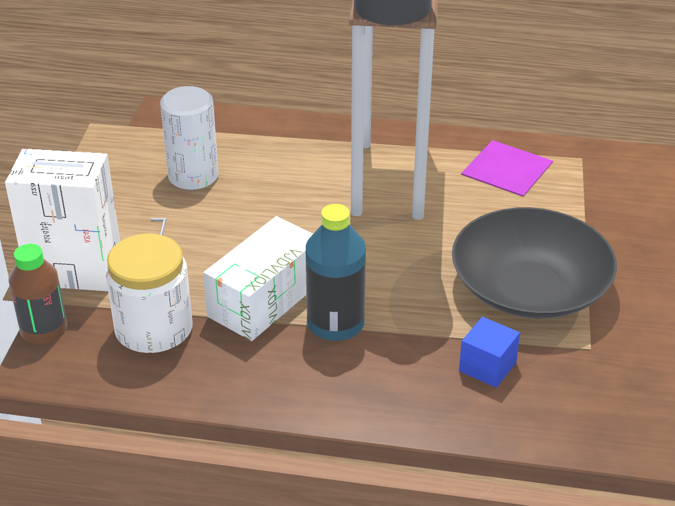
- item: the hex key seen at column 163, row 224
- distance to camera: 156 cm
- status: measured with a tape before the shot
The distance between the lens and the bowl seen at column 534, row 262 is 150 cm.
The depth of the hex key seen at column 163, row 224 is 156 cm.
